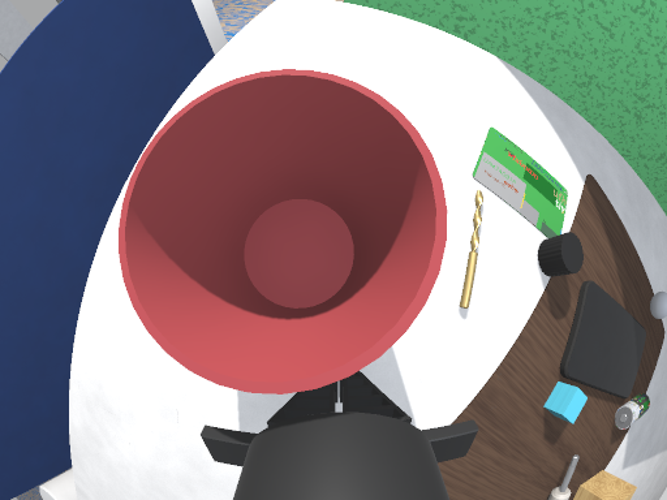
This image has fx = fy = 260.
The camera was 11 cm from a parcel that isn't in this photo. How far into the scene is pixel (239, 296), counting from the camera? 10.7 cm
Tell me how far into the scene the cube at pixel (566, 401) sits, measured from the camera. 10.3 cm
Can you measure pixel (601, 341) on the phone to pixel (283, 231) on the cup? 24.9 cm
